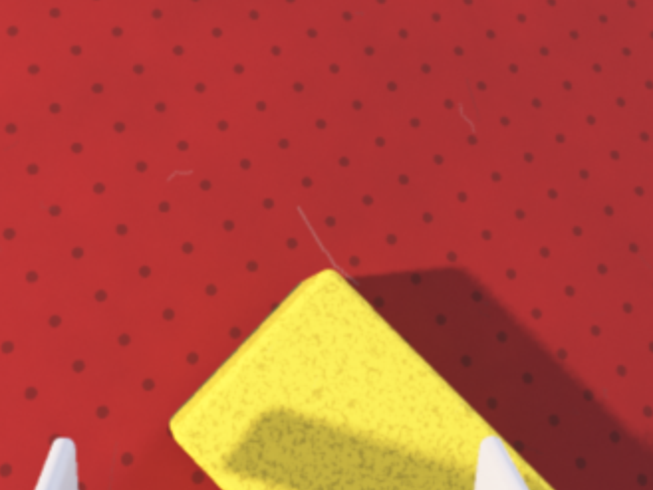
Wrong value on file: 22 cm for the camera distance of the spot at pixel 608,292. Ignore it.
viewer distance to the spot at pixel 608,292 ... 26 cm.
